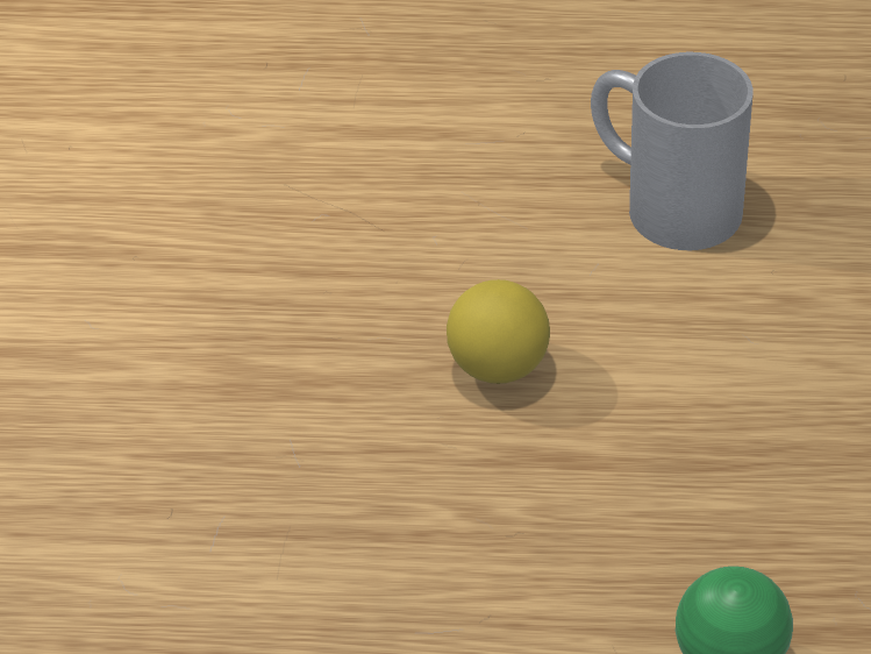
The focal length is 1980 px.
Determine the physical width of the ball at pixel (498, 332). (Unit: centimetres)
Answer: Roughly 5.5 centimetres
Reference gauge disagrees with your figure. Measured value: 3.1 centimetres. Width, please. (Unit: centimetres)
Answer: 3.1 centimetres
